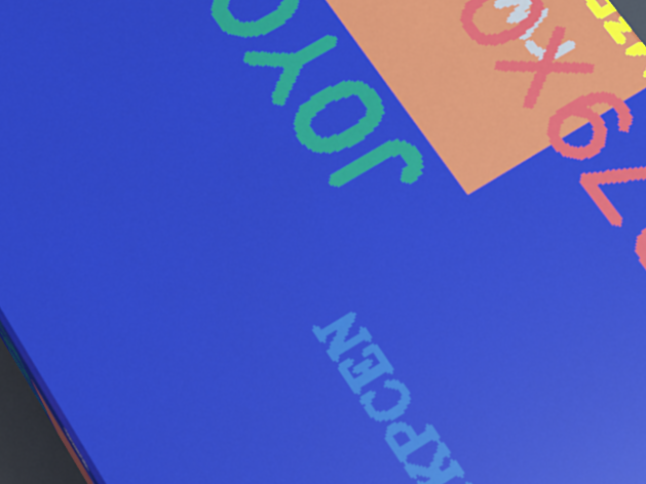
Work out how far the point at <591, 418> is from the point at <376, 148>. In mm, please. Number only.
44
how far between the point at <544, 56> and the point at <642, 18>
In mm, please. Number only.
79
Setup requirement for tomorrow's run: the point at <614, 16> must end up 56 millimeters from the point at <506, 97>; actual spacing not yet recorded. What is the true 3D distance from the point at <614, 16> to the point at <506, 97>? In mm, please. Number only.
19
